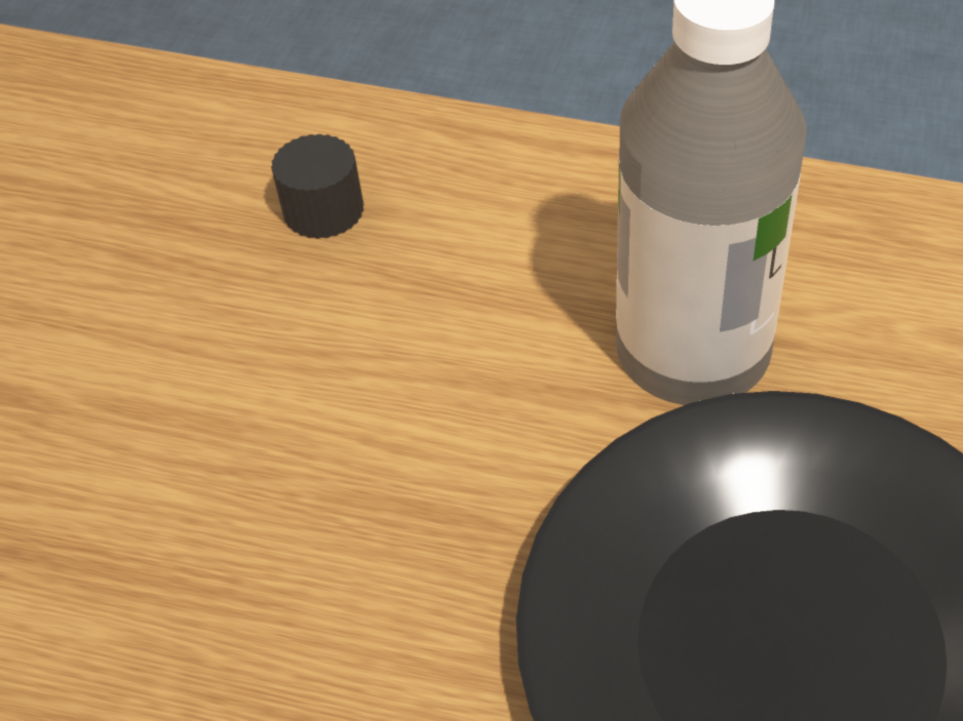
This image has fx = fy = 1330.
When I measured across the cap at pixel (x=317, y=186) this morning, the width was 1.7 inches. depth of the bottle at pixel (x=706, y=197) Depth: 21.7 inches.
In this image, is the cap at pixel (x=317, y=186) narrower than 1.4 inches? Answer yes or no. no
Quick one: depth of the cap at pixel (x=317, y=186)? Depth: 27.6 inches.
